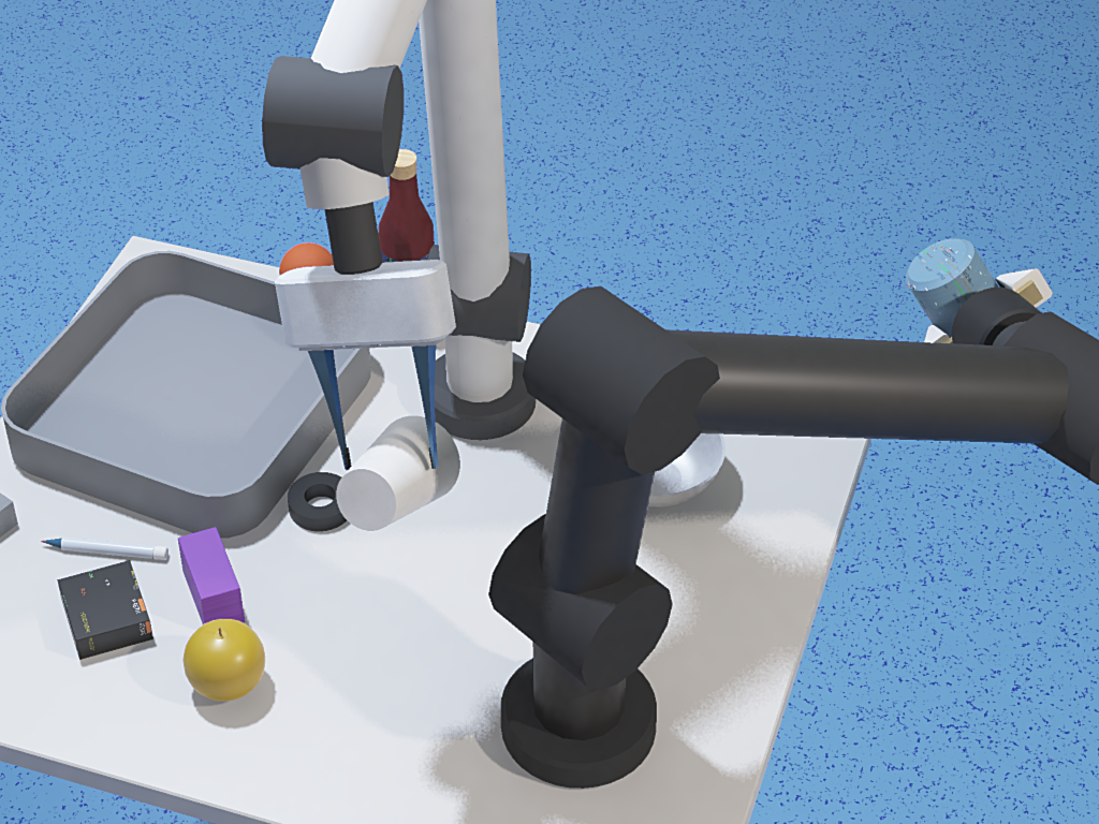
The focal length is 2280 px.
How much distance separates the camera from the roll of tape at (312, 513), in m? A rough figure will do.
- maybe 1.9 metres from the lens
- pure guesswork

2.3

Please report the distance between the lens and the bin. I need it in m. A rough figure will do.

2.5

